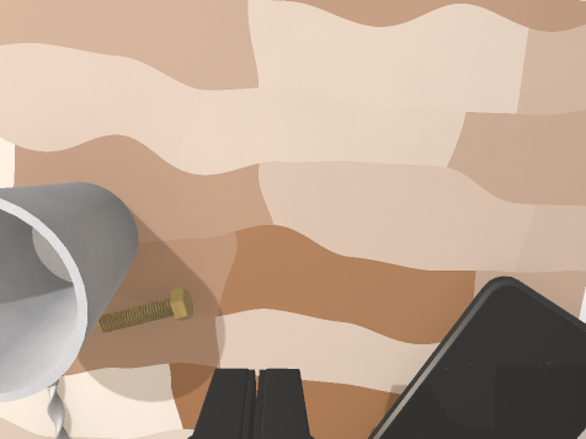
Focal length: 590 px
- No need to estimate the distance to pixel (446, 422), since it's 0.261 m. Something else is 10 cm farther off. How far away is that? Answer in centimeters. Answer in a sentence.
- It works out to 36.1 cm.
